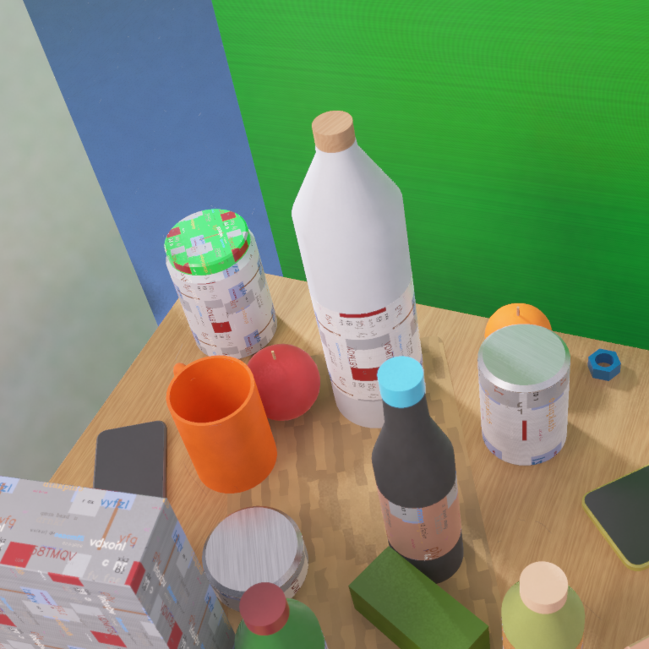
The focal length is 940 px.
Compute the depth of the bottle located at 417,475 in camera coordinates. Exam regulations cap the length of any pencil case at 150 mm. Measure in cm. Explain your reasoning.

True span: about 5.7 cm
Opposite edges: (374, 474), (454, 466)
Span in the image = sqrt((454 - 374)^2 + (474 - 466)^2) = 80 px
Distance = focal length * true span / span in the image = 940 * 5.7 / 80 = 67.0 cm
